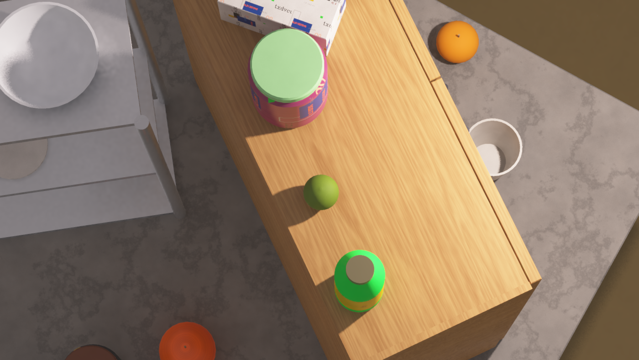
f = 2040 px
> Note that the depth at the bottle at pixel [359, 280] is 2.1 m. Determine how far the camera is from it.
2.1 m.
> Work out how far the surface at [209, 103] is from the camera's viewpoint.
That's 2.74 m.
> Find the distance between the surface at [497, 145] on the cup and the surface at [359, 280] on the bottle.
0.76 m
